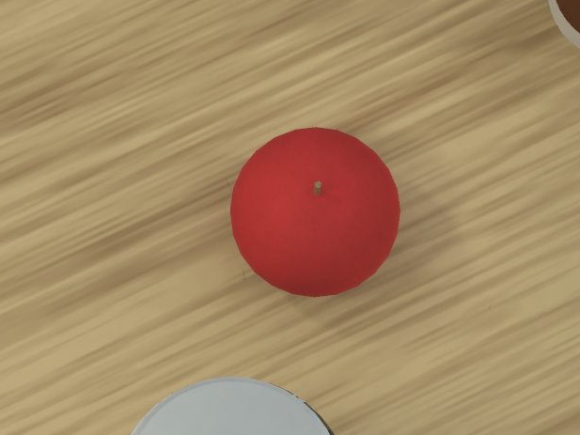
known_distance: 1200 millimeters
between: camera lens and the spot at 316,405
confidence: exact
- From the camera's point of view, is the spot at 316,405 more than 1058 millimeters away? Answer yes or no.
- yes
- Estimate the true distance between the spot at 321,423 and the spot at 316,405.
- I get 201 millimeters.
